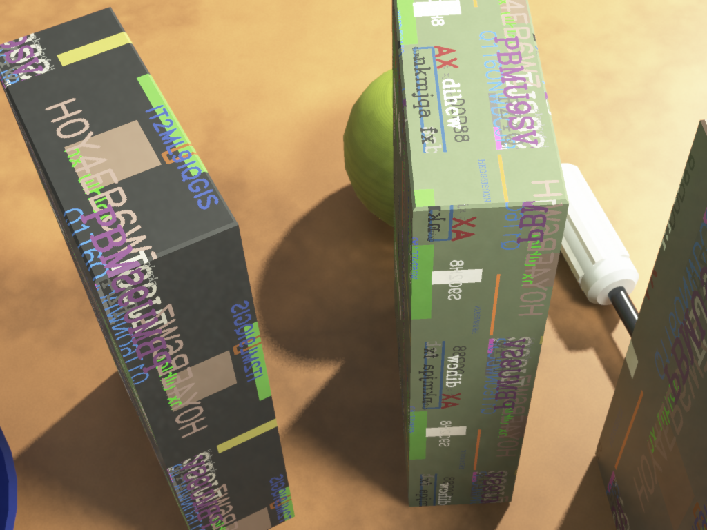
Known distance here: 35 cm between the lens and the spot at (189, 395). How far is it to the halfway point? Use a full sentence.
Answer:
That would be 17.5 cm.
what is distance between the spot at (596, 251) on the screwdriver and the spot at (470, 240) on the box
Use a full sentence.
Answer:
The spot at (596, 251) on the screwdriver and the spot at (470, 240) on the box are 20.7 cm apart.
